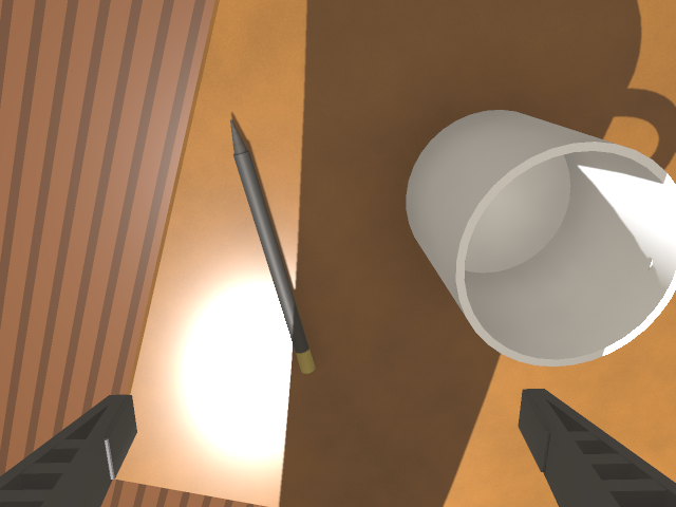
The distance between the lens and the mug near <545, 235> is 29 centimetres.
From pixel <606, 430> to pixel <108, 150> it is 109 centimetres.
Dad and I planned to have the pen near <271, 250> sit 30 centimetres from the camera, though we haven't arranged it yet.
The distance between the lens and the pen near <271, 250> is 28 centimetres.
